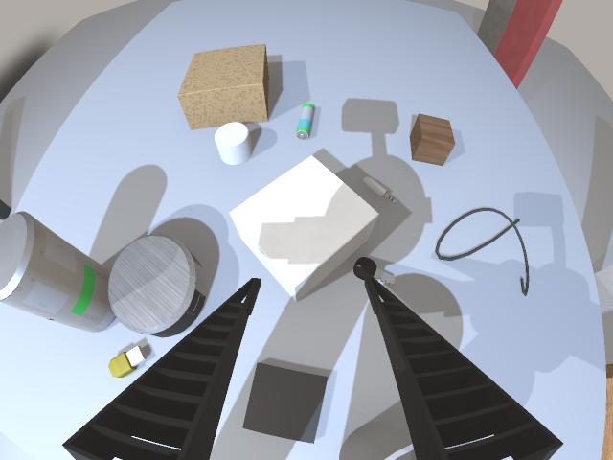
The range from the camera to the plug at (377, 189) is 272 millimetres.
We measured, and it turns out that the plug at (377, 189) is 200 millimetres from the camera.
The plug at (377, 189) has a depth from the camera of 200 millimetres.
